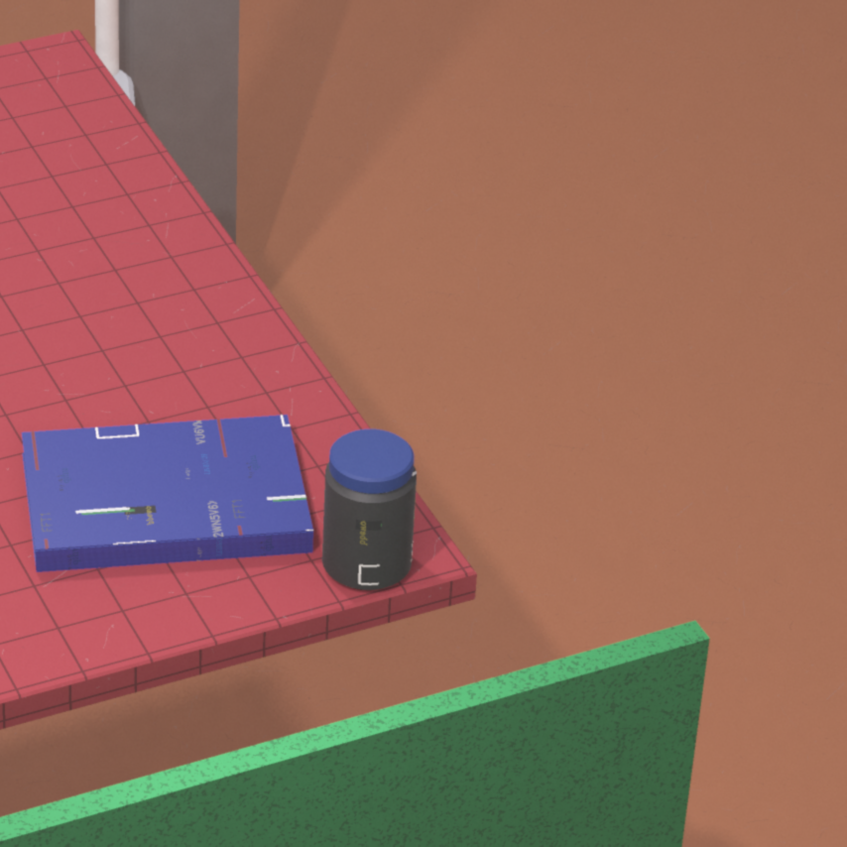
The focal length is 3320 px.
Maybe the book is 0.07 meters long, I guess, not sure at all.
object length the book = 0.22 meters
